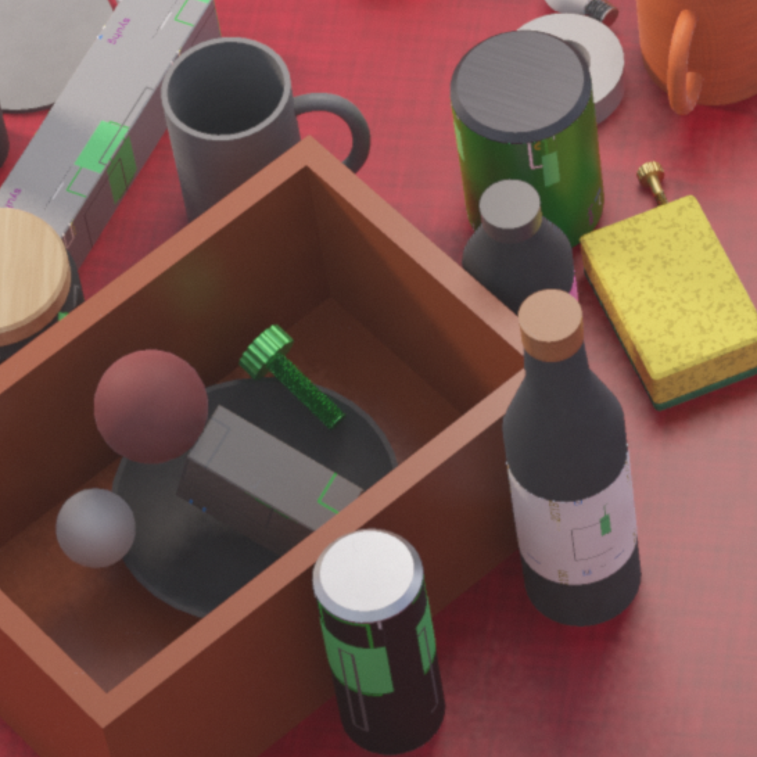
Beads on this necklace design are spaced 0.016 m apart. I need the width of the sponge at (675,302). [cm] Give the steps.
Depth ≈ 277.6 cm
Edge pixels: (616, 332), (733, 272)
Size in pixels = √((733 − 616)² + (332 − 272)²) = 131 px
Focal length ≈ 5340 px
True size = depth × size in pixels ÷ focal length = 277.6 × 131 ÷ 5340 = 6.8 cm
